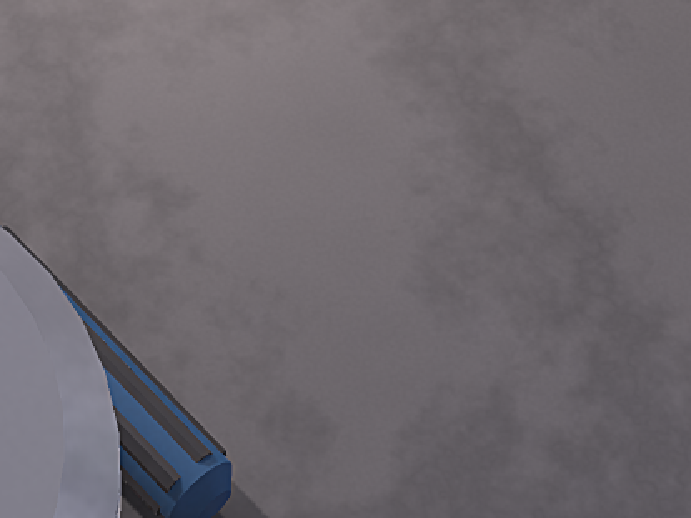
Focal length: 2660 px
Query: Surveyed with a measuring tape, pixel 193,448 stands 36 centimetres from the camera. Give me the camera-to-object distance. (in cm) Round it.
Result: 36 centimetres
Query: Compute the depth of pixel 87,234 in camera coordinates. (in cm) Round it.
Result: 39 centimetres
